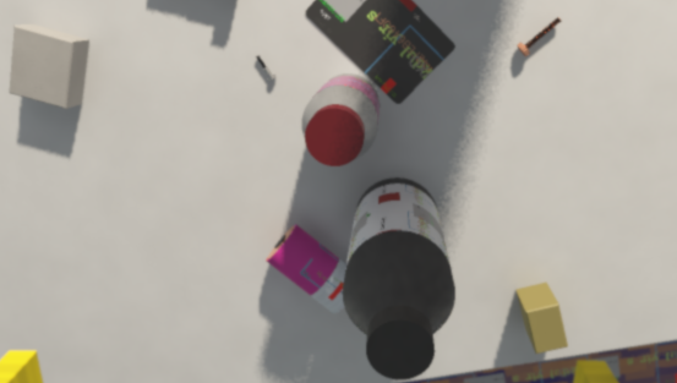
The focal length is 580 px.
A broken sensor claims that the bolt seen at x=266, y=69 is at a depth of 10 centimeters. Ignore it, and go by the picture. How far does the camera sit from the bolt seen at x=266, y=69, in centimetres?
It's 38cm away.
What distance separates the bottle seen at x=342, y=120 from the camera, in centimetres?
It's about 28.7cm away.
